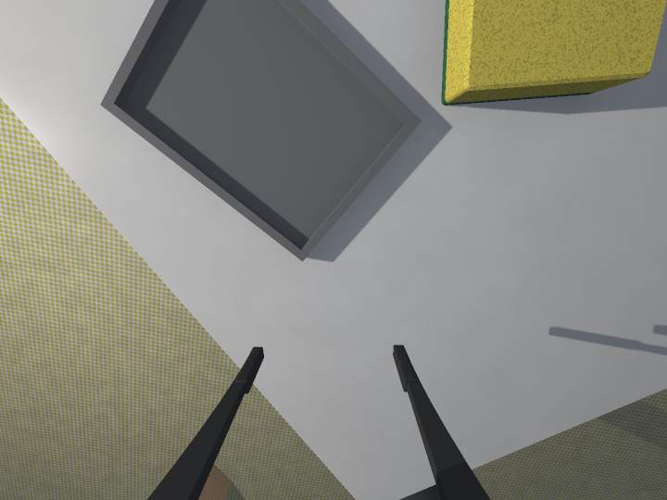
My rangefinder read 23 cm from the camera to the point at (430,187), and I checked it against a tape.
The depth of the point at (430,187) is 23 cm.
